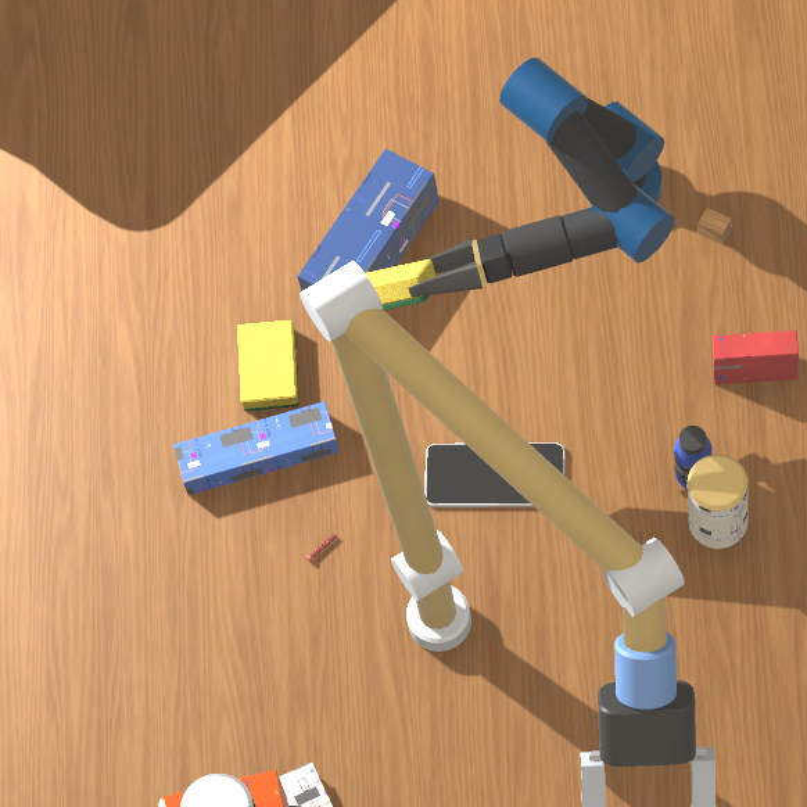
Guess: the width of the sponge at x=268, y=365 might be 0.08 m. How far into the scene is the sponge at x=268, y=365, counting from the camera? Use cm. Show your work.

Actual size: about 6.3 cm
Edge pixels: (240, 367), (295, 364)
Apparent size = sqrt((295 - 240)^2 + (367 - 364)^2) = 55 px
Focal length: about 3520 px
Depth = focal length * actual size / apparent size = 3520 * 6.3 / 55 = 403.2 cm
